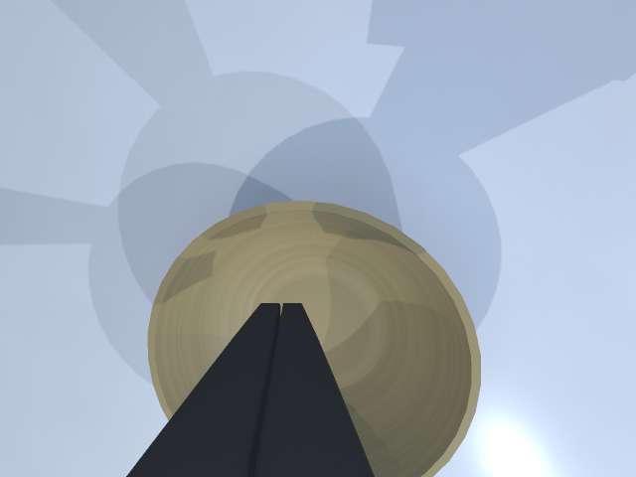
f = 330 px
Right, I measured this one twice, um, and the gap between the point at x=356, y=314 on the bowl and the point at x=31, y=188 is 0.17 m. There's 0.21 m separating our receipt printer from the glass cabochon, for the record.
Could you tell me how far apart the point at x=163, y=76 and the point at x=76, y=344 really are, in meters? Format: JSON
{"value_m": 0.144}
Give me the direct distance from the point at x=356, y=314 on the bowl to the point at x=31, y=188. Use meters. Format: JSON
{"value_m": 0.17}
